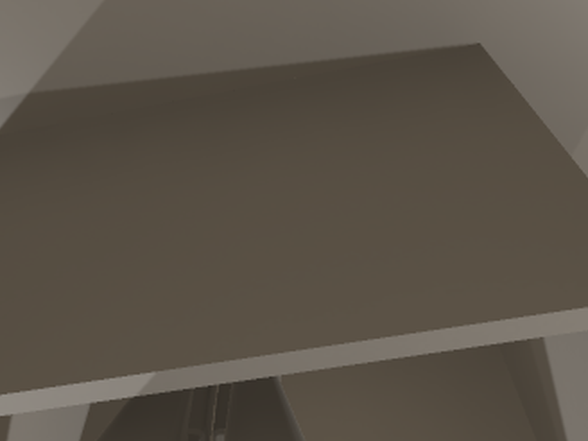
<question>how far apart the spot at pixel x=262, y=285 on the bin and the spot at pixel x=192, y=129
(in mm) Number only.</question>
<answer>48</answer>
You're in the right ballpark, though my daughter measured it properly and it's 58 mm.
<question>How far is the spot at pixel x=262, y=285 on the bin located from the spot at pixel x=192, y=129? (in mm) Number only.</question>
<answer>58</answer>
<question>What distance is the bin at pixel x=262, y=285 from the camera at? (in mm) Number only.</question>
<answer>92</answer>
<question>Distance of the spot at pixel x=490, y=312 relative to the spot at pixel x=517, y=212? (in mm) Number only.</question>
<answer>21</answer>
